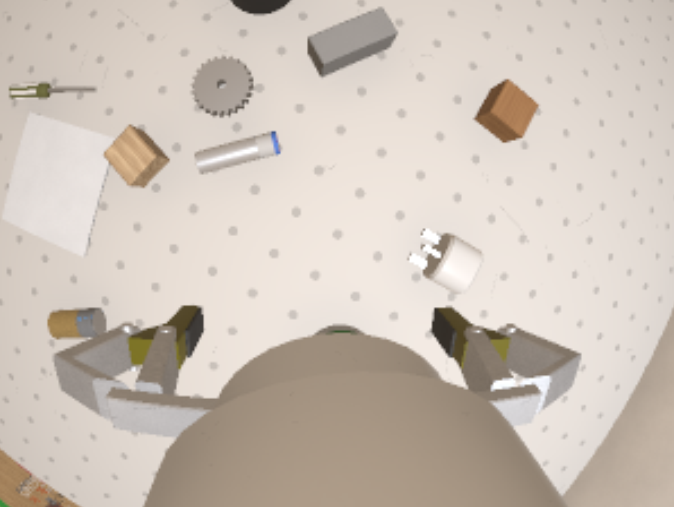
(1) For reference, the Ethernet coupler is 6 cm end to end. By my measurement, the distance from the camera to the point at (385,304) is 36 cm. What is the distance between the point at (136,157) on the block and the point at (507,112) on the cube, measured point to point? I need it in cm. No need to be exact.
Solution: 32 cm
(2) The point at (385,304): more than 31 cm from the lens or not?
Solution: Yep
